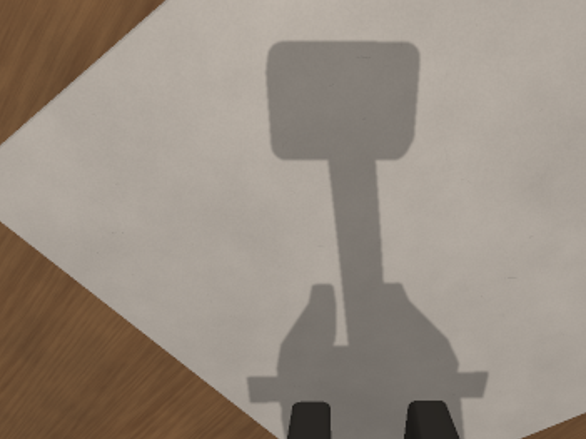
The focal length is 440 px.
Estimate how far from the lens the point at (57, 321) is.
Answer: Looks like 251mm.
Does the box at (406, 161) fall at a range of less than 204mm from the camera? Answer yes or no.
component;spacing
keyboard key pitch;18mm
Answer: yes
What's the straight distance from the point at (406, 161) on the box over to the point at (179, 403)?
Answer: I'd say 220mm.
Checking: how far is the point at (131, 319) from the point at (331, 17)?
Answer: Roughly 140mm in a straight line.
